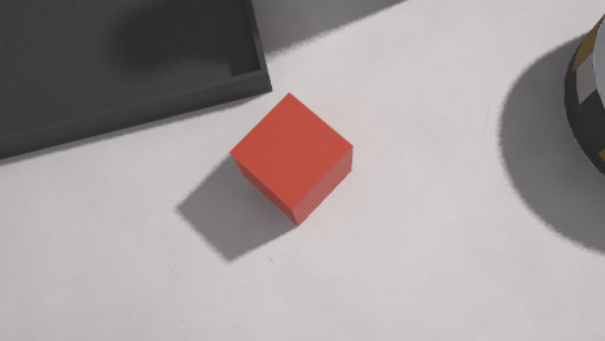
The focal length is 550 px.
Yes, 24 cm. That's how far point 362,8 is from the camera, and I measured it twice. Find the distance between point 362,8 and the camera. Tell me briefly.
Using the given value, 24 cm.
